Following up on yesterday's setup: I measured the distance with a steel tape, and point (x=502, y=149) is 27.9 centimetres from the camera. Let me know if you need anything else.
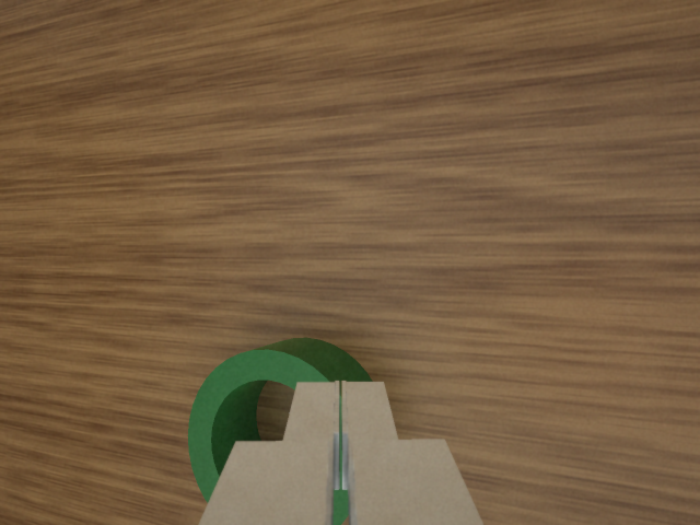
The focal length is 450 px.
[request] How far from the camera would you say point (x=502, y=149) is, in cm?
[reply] 27.9 centimetres
